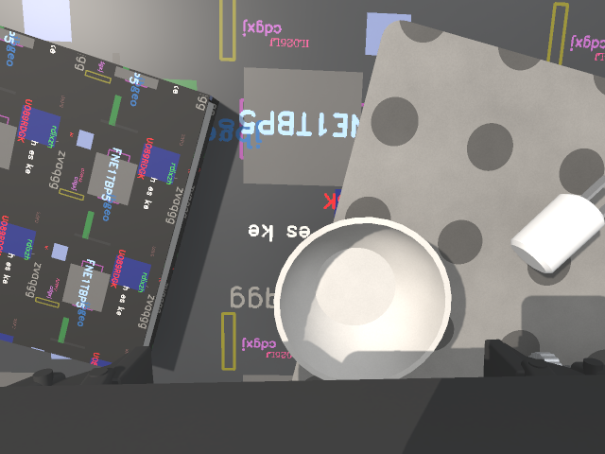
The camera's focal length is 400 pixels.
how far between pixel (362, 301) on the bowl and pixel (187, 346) About 106 mm
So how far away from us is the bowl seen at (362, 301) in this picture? About 230 mm
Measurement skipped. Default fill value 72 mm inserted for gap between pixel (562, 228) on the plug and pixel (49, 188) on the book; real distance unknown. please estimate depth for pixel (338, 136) About 219 mm
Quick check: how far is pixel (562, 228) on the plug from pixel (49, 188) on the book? About 258 mm
